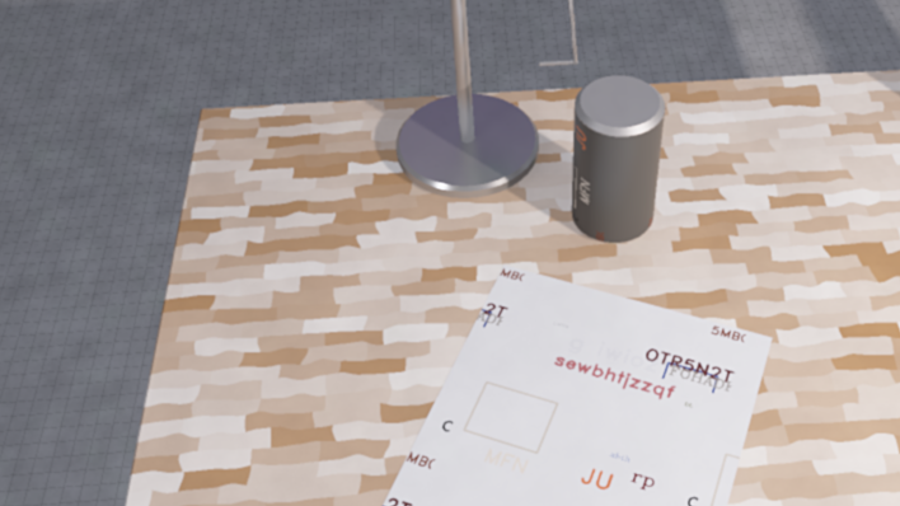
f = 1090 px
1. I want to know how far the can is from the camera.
79 cm
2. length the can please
13.2 cm
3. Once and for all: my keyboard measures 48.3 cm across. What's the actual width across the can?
6.3 cm
